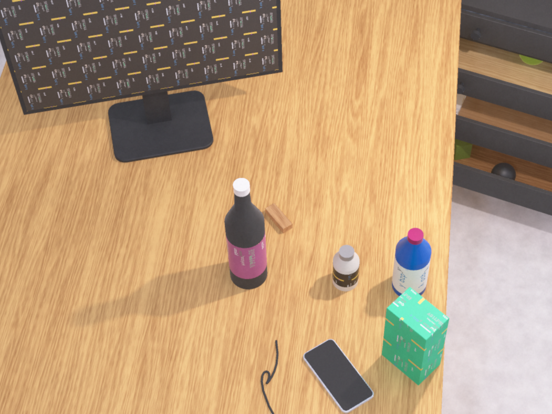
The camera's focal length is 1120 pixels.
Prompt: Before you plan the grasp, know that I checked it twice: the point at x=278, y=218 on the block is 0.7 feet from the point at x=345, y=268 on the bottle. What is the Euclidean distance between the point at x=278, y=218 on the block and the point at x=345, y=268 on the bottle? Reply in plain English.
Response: I get 0.7 feet.

